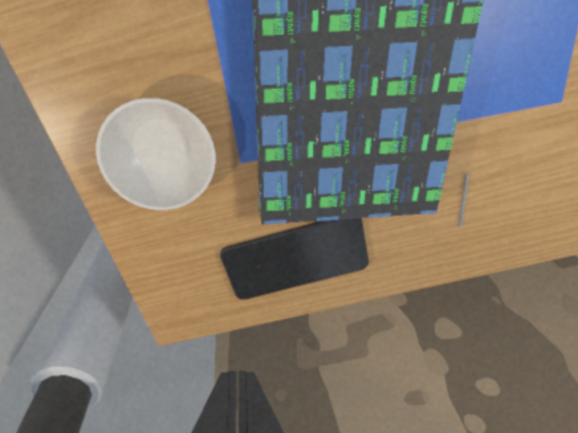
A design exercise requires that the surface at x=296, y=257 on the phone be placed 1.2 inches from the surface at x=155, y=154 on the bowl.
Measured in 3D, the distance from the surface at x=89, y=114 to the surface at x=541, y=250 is 20 inches.
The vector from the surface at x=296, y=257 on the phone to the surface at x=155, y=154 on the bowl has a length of 7.3 inches.
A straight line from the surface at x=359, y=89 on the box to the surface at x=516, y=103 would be 6.4 inches long.
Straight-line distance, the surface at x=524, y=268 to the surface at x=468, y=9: 27.7 inches.
